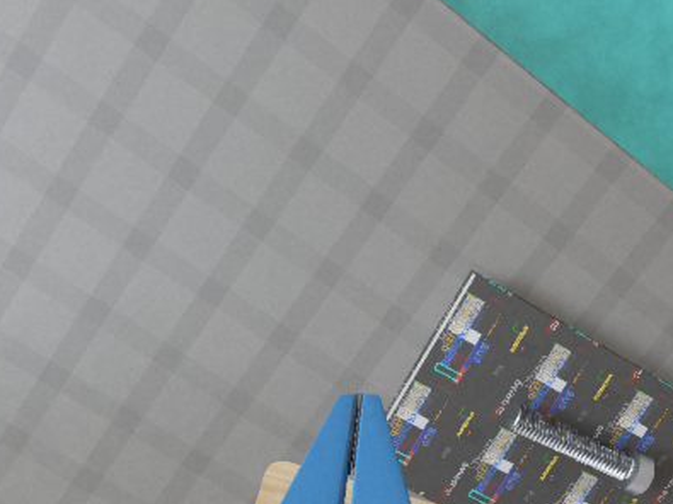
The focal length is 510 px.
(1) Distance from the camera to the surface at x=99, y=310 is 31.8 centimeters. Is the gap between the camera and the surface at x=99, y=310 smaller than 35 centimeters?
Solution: yes
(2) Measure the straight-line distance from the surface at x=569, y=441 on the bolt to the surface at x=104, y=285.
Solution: 27.8 centimeters
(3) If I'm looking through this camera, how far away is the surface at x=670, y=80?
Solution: 97 centimeters
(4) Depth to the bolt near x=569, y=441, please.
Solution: 25.7 centimeters
